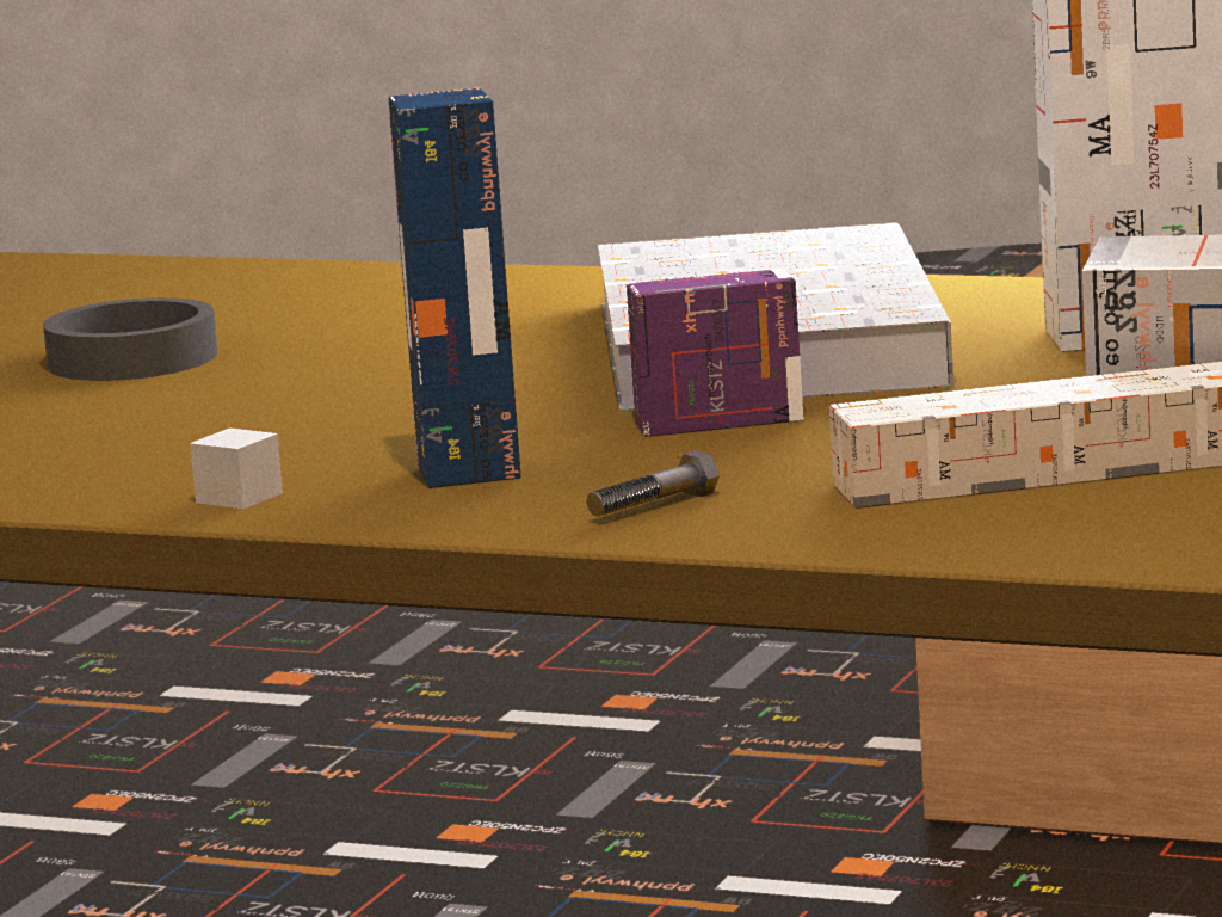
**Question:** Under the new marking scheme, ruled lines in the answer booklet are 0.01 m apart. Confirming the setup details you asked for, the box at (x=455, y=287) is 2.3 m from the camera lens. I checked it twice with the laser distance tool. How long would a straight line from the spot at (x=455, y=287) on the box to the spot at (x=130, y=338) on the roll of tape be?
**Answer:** I get 0.39 m.

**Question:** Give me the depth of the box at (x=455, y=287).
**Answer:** That's given as 2.3 m.

